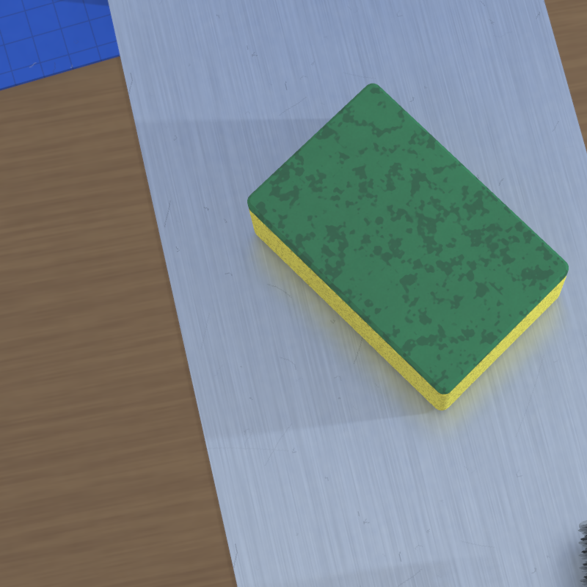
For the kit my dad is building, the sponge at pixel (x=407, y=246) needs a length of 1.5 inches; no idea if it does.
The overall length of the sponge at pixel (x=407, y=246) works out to 3.8 inches.
